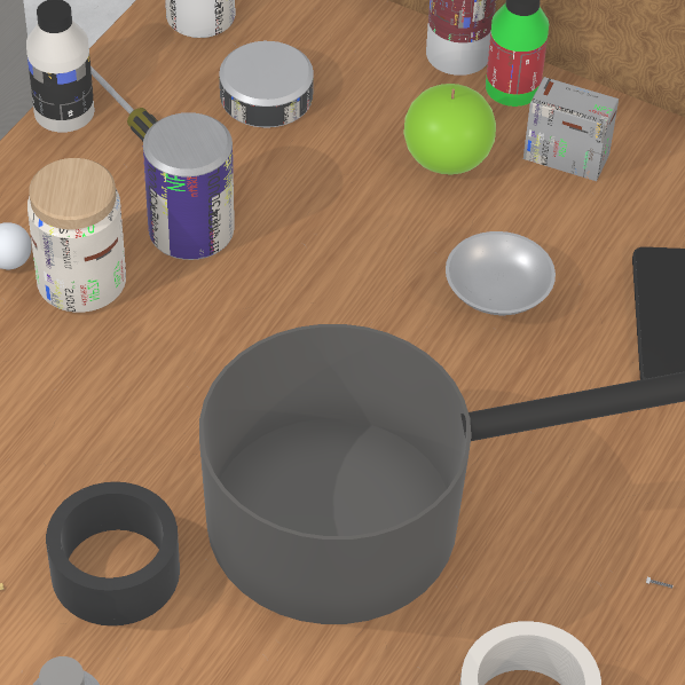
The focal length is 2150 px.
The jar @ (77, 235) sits 5.6 ft from the camera.
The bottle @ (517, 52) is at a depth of 6.3 ft.
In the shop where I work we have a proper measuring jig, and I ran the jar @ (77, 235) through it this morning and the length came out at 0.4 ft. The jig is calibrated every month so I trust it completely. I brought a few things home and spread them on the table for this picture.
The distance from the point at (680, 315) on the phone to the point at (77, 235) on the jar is 1.6 ft.
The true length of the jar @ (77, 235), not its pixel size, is 0.4 ft.
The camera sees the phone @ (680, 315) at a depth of 5.5 ft.
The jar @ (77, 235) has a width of 0.2 ft.
